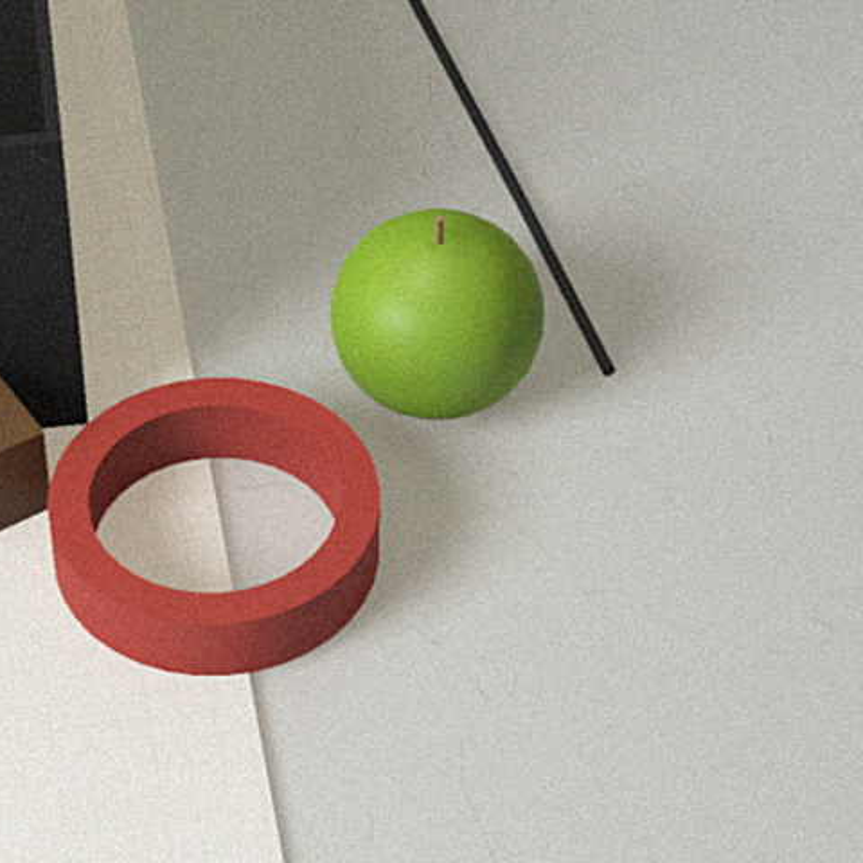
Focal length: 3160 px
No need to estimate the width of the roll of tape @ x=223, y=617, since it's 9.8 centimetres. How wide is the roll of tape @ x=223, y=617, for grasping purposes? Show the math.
Physical size = 9.8 cm (from the question)
No estimate is needed, so the answer is 9.8 cm.
